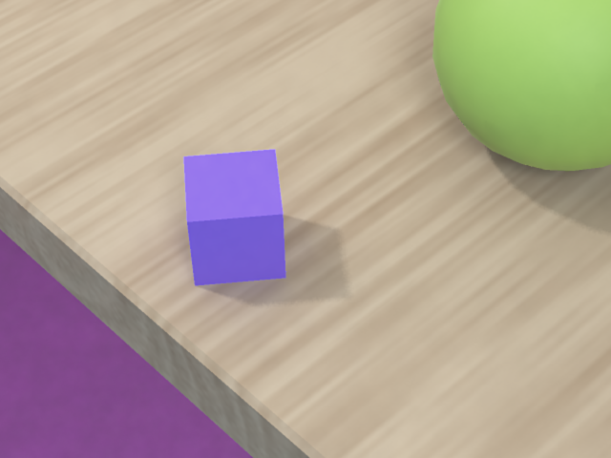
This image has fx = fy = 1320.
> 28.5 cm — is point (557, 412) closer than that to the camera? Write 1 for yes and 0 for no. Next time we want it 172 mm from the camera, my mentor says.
0
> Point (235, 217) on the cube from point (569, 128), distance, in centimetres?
9.7 cm
